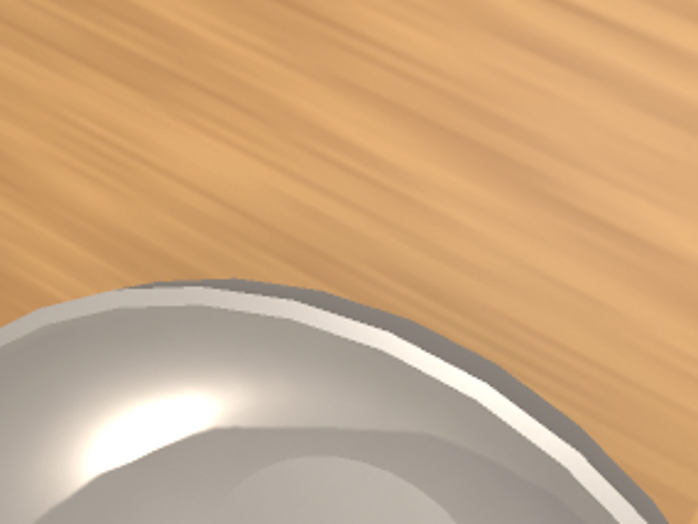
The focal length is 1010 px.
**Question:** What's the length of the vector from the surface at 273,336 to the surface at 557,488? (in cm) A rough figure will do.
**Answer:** 6 cm

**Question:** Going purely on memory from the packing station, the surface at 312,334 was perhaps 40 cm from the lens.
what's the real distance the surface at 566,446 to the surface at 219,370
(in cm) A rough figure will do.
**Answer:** 9 cm

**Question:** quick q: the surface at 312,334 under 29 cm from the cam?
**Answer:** yes

